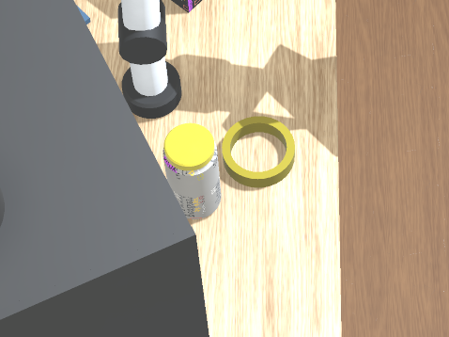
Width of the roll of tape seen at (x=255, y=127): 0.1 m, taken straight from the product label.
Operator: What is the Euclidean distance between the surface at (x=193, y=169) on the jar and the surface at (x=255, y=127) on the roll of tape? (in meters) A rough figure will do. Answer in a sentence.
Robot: Between the surface at (x=193, y=169) on the jar and the surface at (x=255, y=127) on the roll of tape, the distance is 0.2 m.
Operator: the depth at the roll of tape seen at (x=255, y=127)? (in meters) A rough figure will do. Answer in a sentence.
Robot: Measured from the camera, the roll of tape seen at (x=255, y=127) is 1.9 m away.
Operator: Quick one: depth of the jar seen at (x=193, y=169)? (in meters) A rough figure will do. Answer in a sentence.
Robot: The camera sees the jar seen at (x=193, y=169) at a depth of 1.8 m.
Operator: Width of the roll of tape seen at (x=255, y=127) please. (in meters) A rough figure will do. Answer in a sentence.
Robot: Width-wise, the roll of tape seen at (x=255, y=127) comes in at 0.1 m.
